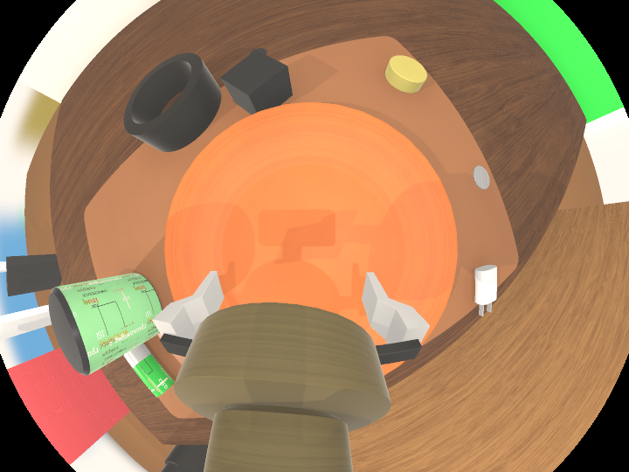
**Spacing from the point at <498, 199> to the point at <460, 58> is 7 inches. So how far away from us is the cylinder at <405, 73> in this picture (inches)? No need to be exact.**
Approximately 5 inches.

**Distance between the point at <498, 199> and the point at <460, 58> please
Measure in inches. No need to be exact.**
7 inches.

